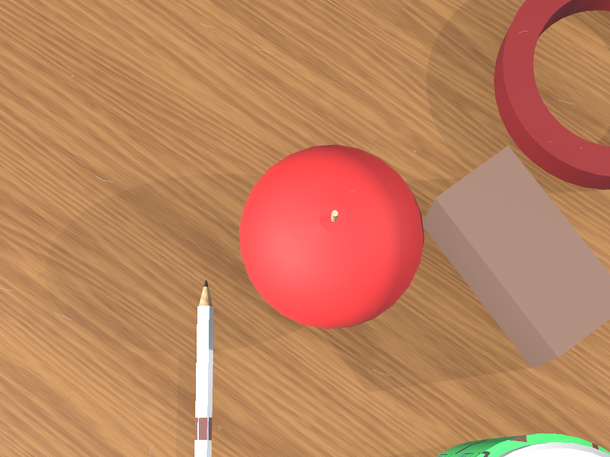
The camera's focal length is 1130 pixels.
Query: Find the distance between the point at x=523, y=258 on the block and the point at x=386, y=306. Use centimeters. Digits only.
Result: 6
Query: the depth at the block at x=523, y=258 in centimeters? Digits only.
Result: 46.8
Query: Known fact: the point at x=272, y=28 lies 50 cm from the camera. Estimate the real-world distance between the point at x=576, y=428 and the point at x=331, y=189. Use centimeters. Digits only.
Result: 14.9
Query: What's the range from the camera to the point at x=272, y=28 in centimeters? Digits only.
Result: 50
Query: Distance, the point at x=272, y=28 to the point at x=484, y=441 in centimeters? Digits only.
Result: 20.7
